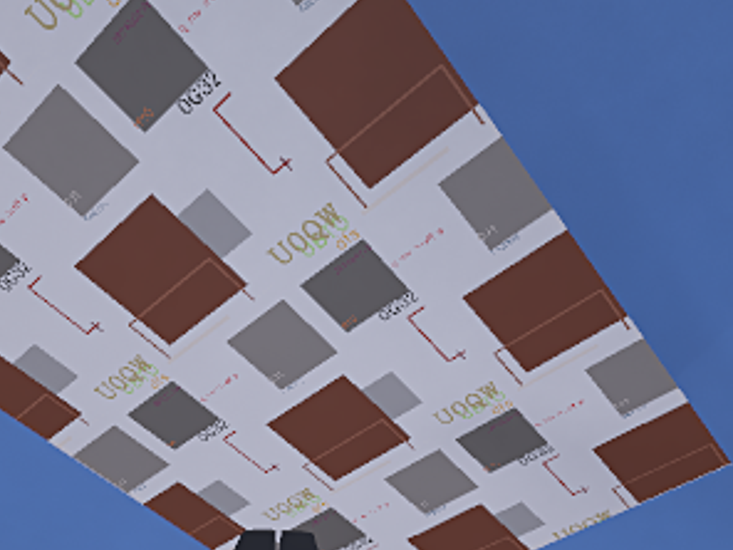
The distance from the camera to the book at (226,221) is 4.9 in.
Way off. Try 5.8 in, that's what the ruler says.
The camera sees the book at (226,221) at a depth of 5.8 in.
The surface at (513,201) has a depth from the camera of 5.8 in.
